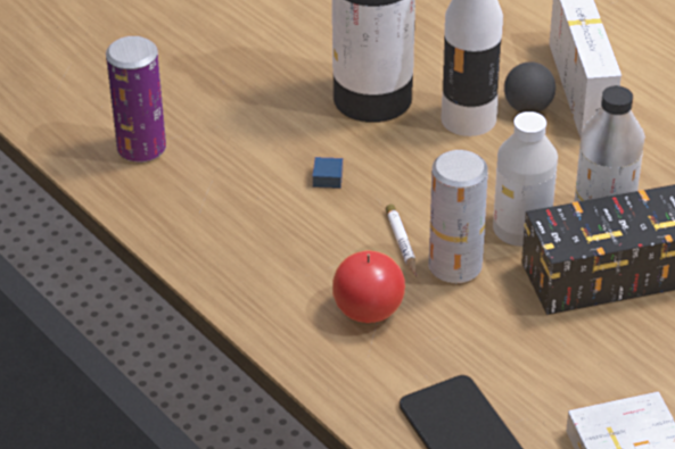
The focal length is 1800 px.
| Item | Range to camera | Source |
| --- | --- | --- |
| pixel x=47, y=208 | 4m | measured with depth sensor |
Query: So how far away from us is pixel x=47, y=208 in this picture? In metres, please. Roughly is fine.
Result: You said it's 4m.
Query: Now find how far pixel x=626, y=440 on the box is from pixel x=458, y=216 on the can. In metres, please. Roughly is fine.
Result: It comes to 0.3m.
